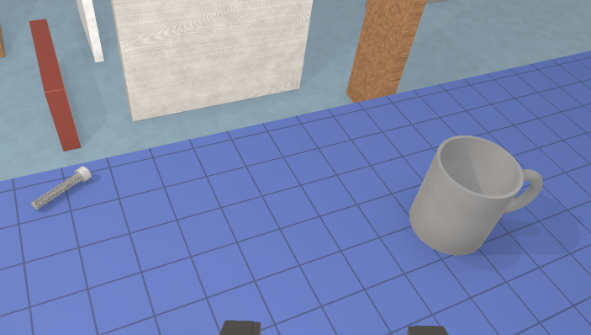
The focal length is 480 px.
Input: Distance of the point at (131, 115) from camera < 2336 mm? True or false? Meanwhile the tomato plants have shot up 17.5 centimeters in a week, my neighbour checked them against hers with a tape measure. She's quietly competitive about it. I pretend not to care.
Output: True.
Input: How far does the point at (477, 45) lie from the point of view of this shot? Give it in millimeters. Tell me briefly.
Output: The range from the camera to the point at (477, 45) is 2556 mm.
